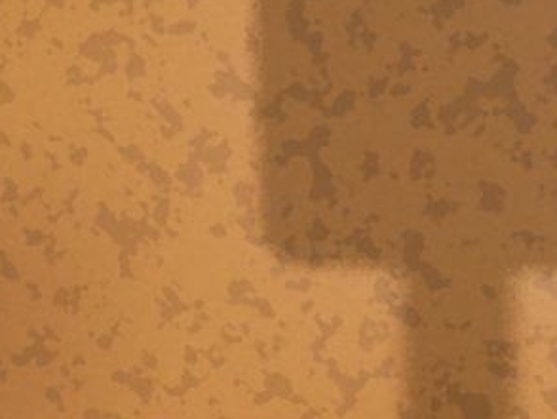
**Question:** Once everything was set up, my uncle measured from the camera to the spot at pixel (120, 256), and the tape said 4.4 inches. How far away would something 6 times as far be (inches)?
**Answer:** That comes to 26.4 inches.

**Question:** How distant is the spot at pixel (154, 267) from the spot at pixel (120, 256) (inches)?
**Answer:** 0.2 inches

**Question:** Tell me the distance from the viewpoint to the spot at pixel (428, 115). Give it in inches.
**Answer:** That's 3.8 inches.

